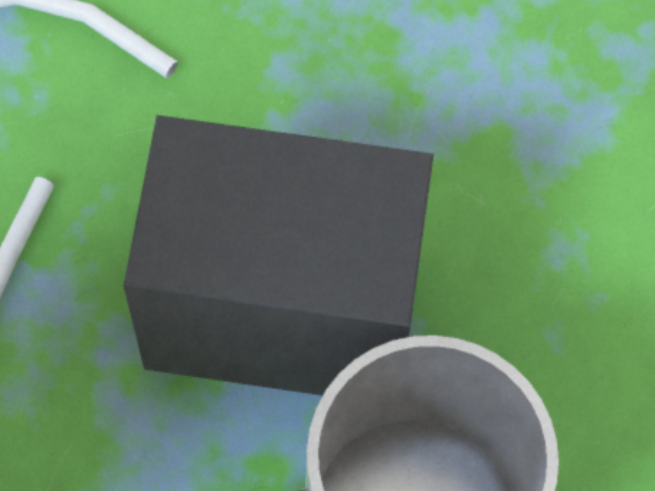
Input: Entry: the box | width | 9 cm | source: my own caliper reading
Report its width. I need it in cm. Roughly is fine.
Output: 9 cm
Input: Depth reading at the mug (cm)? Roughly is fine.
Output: about 65 cm
